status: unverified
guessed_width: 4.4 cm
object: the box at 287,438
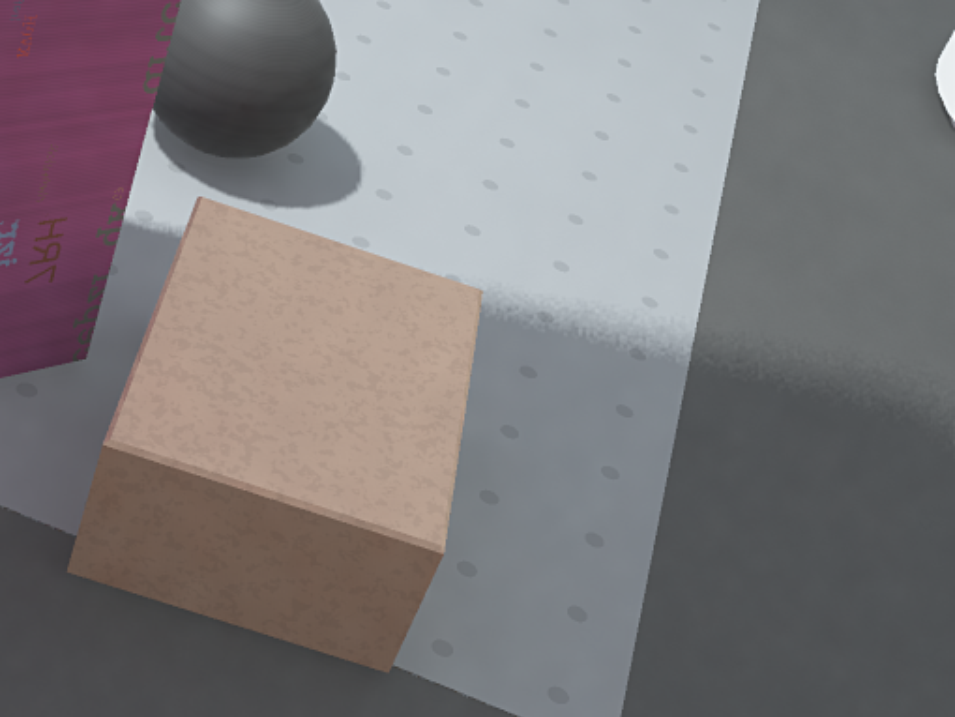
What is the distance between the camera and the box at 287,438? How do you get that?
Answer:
True span ~ 5.1 cm
Endpoints: (128, 382), (451, 489)
Span in the image = sqrt((451 - 128)**2 + (489 - 382)**2) = 340 px
Focal length ~ 1890 px
Depth = focal length * true span / span in the image = 1890 * 5.1 / 340 = 28.4 cm
